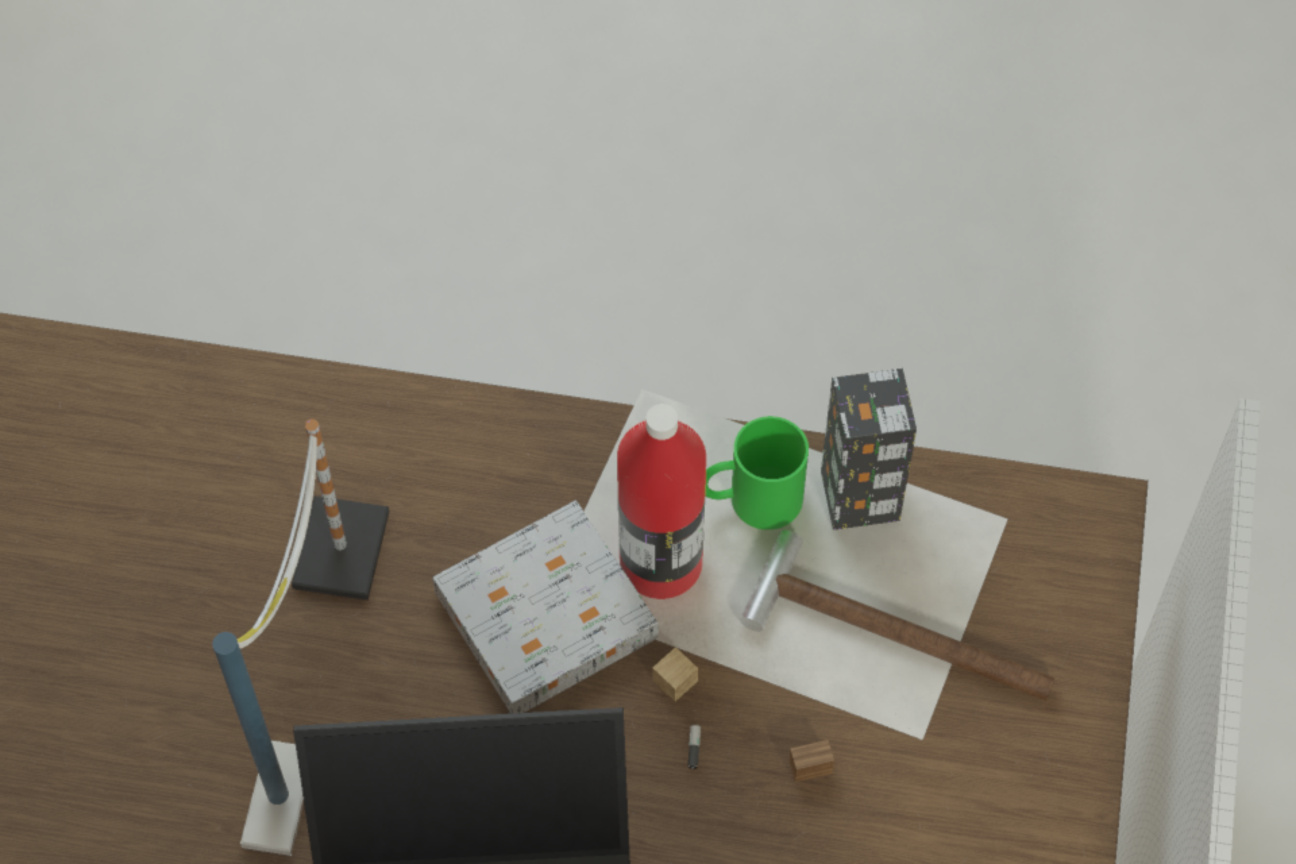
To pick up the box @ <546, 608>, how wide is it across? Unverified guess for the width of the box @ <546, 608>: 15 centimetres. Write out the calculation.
Depth ≈ 267.2 cm
Edge pixels: (471, 648), (619, 565)
Span in the image = √((619 − 471)² + (648 − 565)²) = 170 px
Focal length ≈ 2600 px
True span = depth × span in the image / focal length = 267.2 × 170 / 2600 = 17.5 cm
